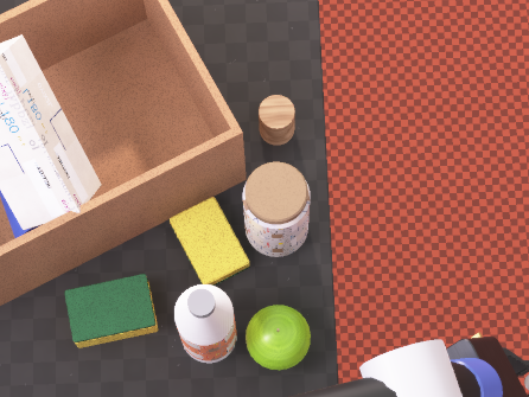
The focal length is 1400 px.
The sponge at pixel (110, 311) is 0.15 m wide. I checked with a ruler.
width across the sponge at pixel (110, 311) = 0.15 m
